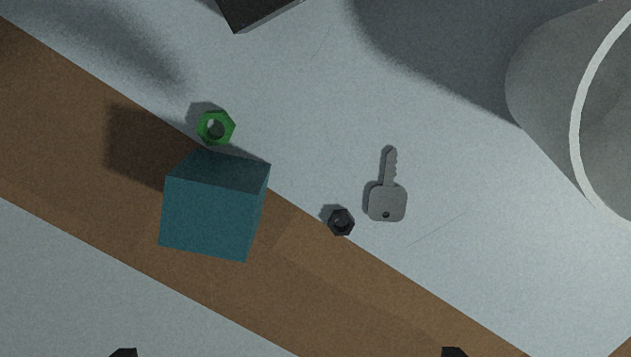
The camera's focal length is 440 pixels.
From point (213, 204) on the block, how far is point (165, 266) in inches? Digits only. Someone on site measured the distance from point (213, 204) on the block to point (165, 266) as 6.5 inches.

6.5

